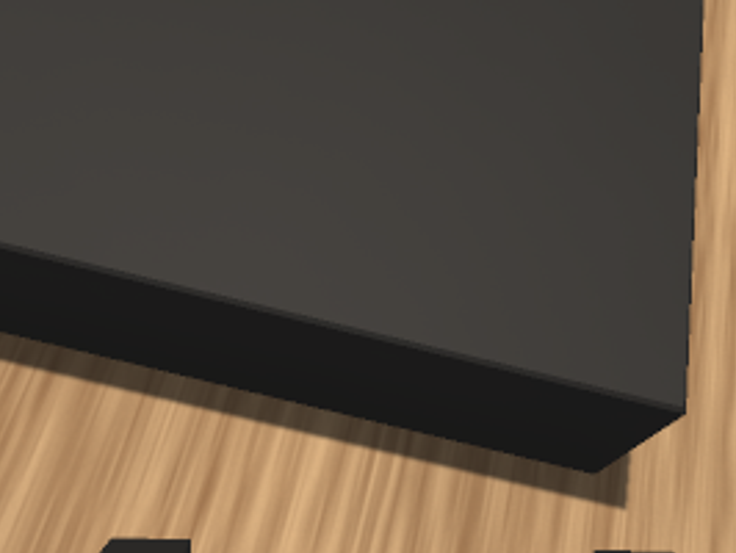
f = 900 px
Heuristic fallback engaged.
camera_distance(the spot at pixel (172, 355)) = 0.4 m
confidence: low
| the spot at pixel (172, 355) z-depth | 0.187 m |
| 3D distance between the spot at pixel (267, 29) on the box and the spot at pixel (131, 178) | 0.042 m |
